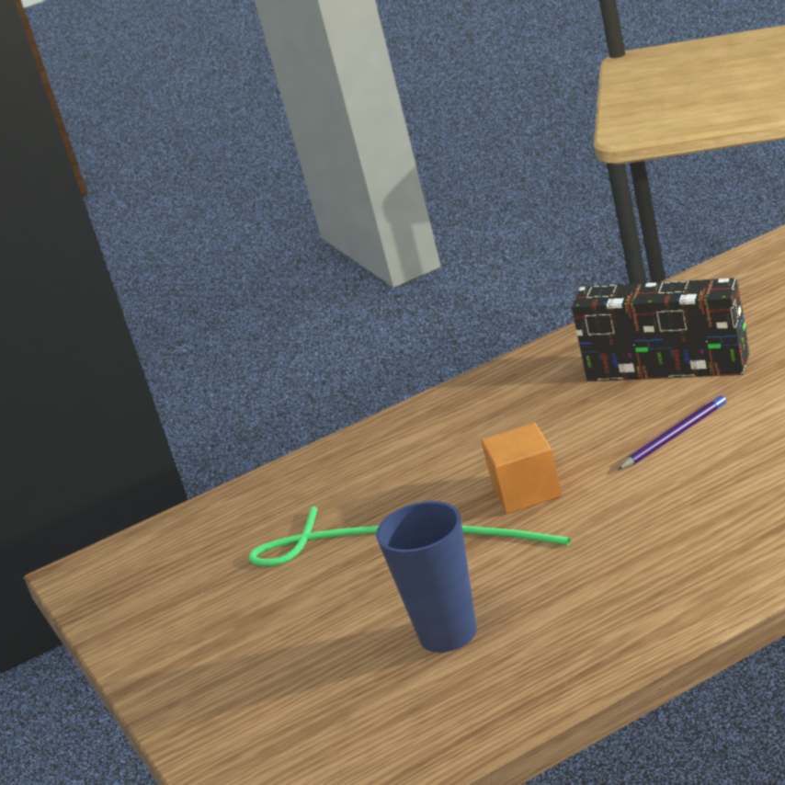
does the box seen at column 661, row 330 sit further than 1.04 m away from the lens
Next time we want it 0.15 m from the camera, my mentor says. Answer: Yes
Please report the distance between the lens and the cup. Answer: Roughly 1.49 m
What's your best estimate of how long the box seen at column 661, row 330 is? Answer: Roughly 0.17 m
